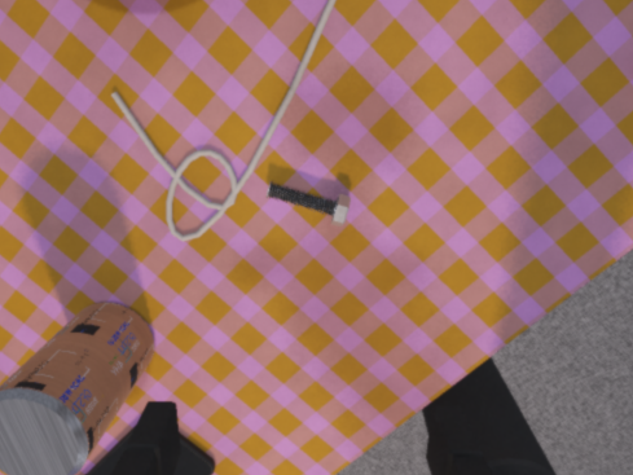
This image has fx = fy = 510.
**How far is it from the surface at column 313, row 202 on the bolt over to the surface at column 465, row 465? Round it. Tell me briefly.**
0.25m or so.

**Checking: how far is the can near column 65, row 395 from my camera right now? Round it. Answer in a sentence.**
I'd say 0.28m.

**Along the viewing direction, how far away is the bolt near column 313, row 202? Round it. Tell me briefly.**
Depth: 0.34m.

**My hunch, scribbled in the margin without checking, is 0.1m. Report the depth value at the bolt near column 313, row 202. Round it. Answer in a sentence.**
I'd say 0.34m.

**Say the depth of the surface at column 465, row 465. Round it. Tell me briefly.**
Roughly 0.11m.

